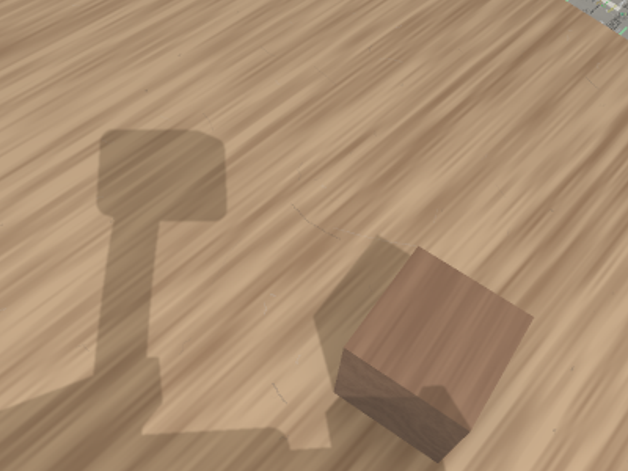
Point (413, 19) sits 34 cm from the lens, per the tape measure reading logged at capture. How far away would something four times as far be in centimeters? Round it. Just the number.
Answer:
136
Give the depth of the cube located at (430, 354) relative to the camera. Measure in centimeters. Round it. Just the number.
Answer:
19
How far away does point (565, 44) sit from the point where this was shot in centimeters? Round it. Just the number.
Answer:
34
